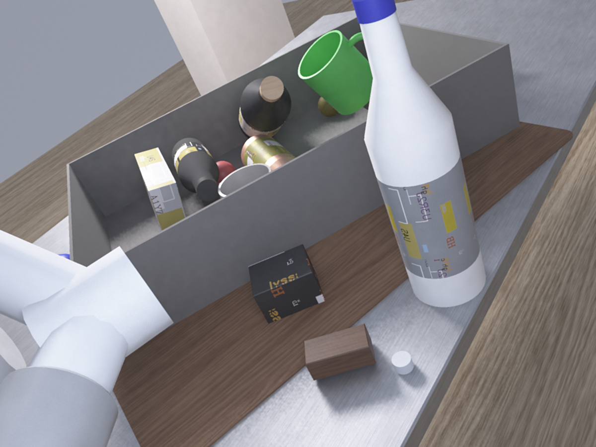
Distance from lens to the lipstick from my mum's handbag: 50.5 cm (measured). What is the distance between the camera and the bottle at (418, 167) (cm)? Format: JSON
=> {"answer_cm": 43.5}
